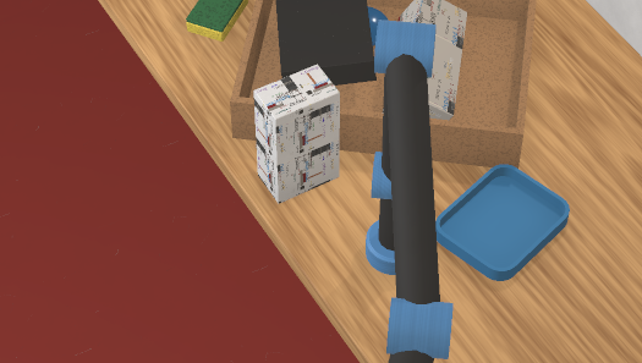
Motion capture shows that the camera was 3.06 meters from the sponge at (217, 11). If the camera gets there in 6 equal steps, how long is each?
0.51 meters

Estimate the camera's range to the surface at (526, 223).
around 2.77 meters

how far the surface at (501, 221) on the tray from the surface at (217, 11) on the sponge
around 0.71 meters

